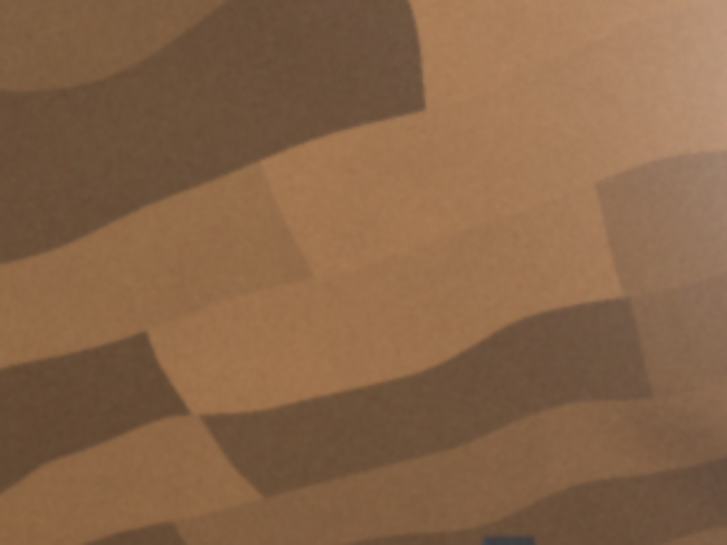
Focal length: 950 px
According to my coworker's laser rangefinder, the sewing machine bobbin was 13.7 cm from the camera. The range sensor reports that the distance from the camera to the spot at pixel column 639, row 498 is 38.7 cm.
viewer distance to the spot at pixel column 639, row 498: 38.7 cm
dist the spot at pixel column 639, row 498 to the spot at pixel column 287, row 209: 19.7 cm
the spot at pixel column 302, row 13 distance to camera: 26 cm
